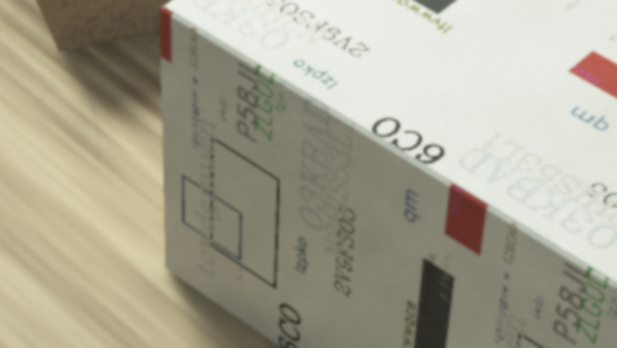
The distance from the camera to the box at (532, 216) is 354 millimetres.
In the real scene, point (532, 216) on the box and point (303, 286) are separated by 68 millimetres, point to point.
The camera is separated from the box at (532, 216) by 354 millimetres.
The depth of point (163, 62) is 399 millimetres.
